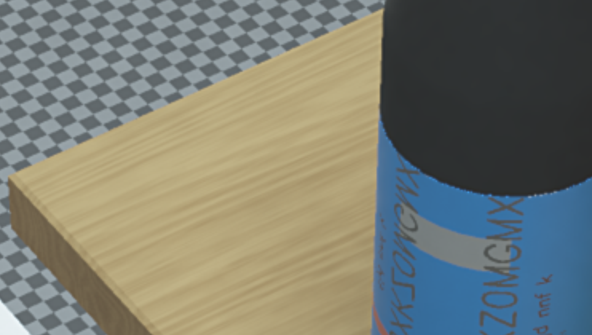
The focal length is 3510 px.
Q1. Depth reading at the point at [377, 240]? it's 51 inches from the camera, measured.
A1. 51 inches

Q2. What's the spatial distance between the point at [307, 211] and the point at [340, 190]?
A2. 0.8 inches

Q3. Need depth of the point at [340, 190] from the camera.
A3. 58.7 inches

